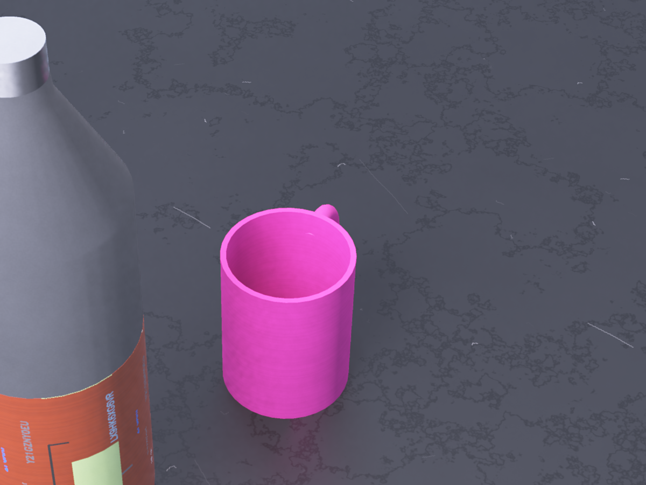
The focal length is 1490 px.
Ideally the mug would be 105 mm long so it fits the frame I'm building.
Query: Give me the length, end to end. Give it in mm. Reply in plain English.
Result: That's around 118 mm.
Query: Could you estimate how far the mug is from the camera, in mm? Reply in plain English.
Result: The mug sits about 786 mm away.
